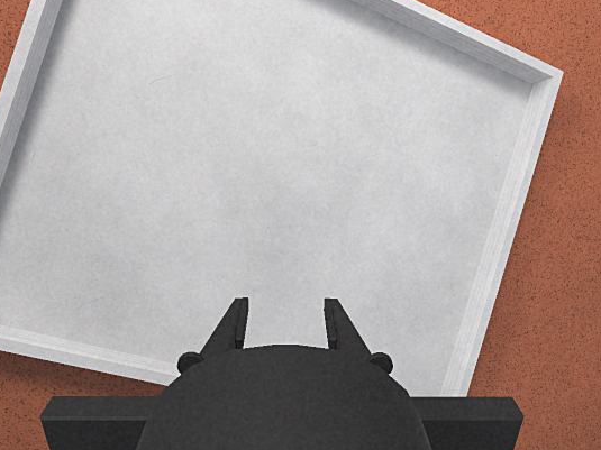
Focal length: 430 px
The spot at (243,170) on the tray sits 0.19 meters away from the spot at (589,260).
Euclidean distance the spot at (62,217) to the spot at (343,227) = 0.116 meters
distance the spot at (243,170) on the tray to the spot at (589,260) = 0.19 meters
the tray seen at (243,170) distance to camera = 0.183 meters
